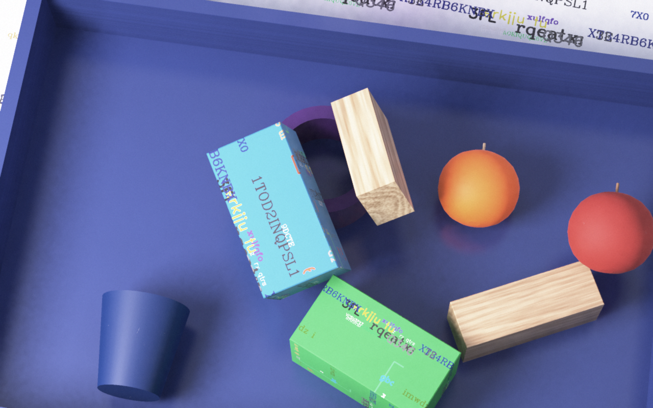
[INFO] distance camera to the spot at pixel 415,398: 4.4 ft
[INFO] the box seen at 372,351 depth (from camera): 4.4 ft
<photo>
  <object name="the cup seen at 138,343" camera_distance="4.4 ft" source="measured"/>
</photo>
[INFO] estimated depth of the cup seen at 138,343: 4.4 ft
